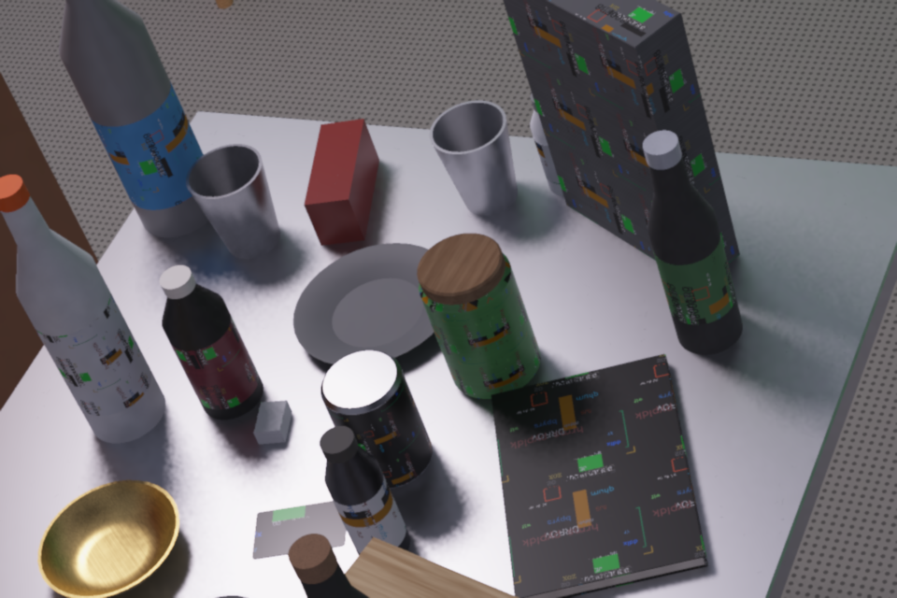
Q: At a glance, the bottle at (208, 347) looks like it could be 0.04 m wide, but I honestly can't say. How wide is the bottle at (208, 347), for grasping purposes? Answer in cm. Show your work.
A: Depth ≈ 208.3 cm
Endpoints: (176, 356), (236, 326)
Apparent size = sqrt((236 - 176)^2 + (356 - 326)^2) = 67 px
Focal length ≈ 2270 px
Real size = depth * apparent size / focal length = 208.3 * 67 / 2270 = 6.1 cm
